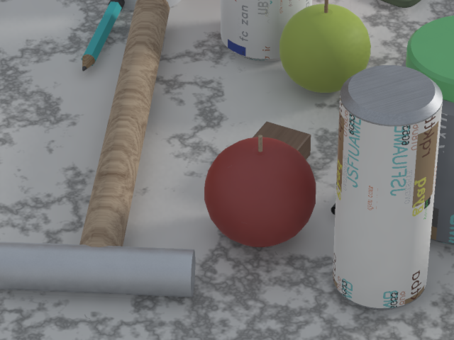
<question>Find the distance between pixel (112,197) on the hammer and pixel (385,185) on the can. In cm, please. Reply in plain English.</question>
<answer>I'd say 18.1 cm.</answer>
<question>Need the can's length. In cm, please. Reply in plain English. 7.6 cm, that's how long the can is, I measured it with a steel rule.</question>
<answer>It's 7.6 cm long.</answer>
